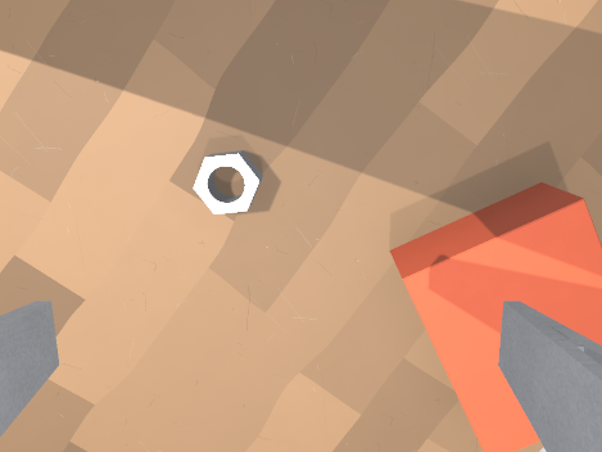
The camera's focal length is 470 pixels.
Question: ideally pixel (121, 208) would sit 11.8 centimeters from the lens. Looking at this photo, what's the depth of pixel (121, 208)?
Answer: 33.9 centimeters

